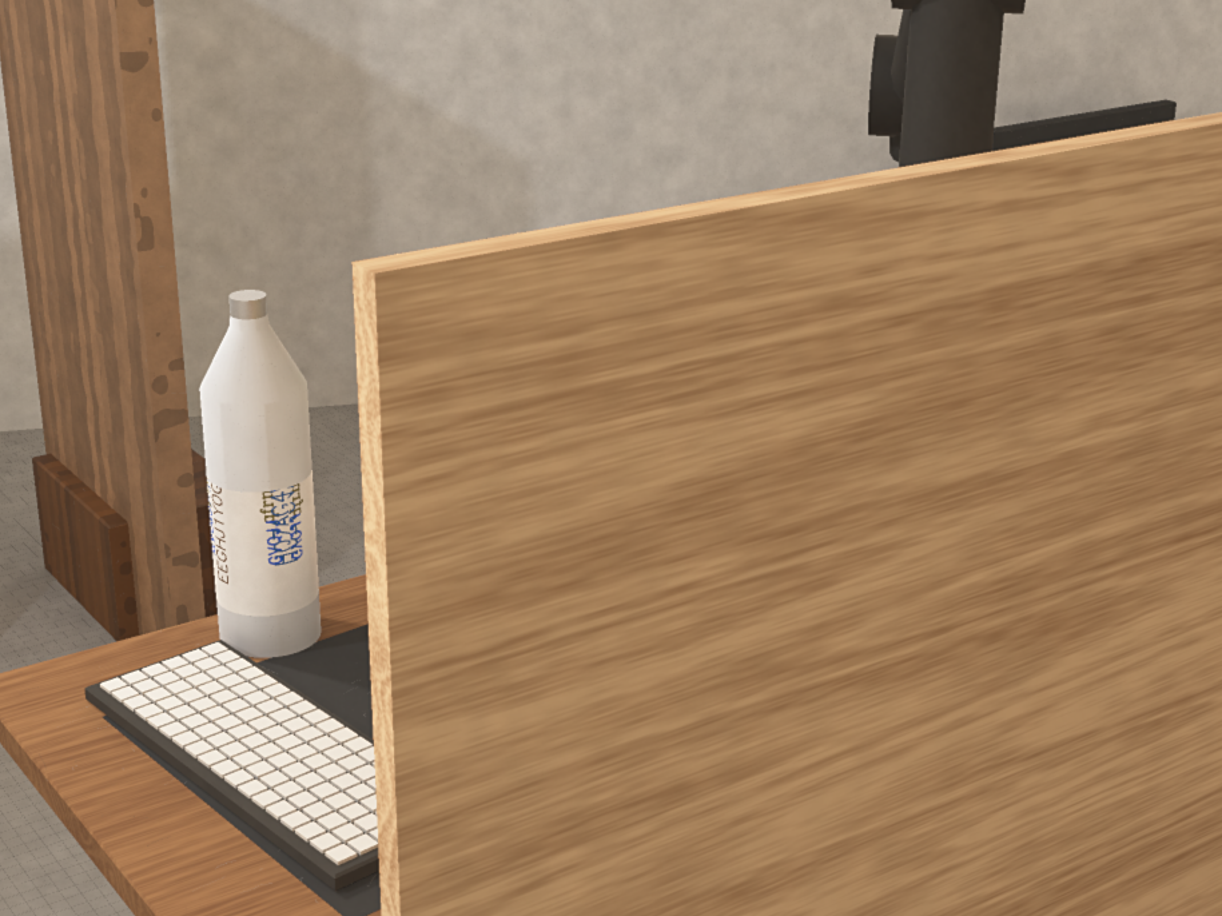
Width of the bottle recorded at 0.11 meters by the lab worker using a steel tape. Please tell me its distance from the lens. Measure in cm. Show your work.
Actual size ≈ 11.0 cm (from the question)
Opposite edges: (208, 477), (311, 469)
Apparent size = sqrt((311 - 208)^2 + (477 - 469)^2) = 103 px
Focal length ≈ 1910 px
Distance = focal length * actual size / apparent size = 1910 * 11.0 / 103 = 204.0 cm
